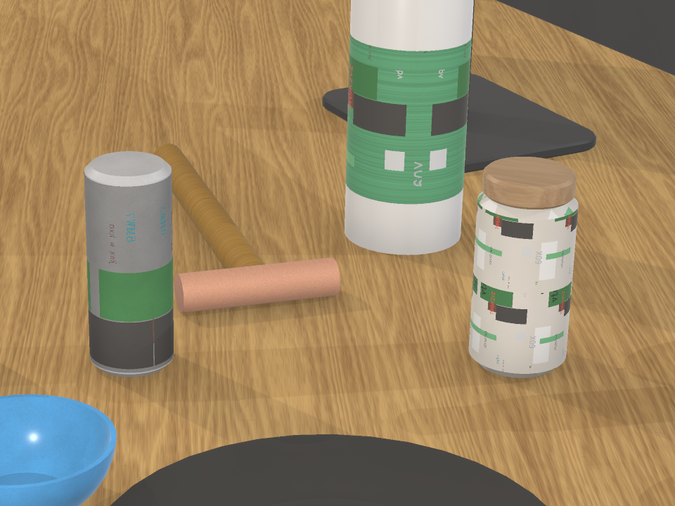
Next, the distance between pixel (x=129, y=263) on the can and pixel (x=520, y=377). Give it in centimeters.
approximately 25.7 cm

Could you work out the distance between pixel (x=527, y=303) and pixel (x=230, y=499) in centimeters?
approximately 24.5 cm

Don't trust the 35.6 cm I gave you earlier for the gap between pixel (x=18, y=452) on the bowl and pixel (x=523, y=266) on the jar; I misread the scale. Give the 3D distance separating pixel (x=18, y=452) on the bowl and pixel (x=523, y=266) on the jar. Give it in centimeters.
approximately 32.5 cm

